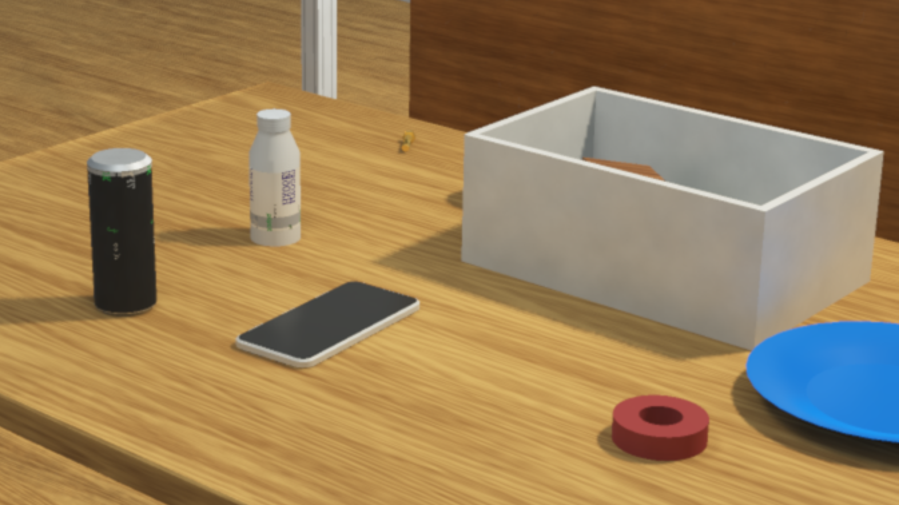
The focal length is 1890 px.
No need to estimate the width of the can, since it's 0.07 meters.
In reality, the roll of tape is 0.09 meters wide.
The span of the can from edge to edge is 0.07 meters.
